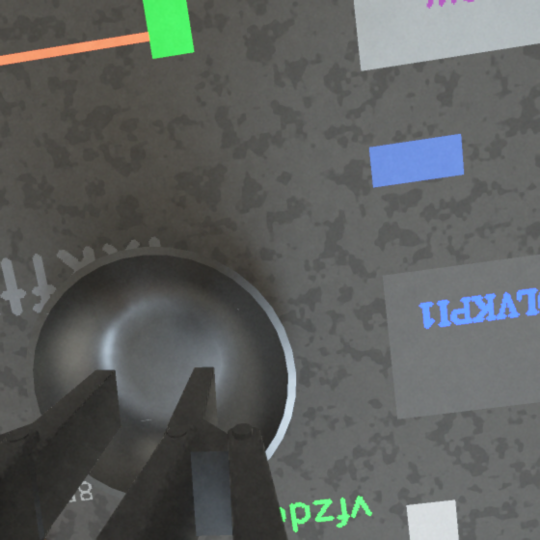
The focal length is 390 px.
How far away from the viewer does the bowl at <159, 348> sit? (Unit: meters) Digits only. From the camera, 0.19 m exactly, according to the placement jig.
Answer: 0.19
